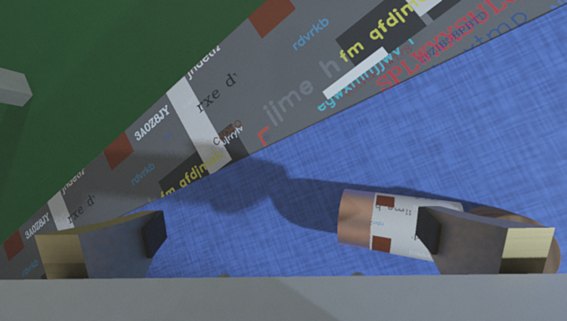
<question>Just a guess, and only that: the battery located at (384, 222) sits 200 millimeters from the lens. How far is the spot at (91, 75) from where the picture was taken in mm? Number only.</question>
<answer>1349</answer>
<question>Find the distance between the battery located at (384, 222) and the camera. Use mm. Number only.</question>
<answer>148</answer>
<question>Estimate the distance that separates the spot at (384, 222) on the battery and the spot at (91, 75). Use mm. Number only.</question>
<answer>1599</answer>
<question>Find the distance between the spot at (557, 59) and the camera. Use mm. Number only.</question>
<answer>152</answer>
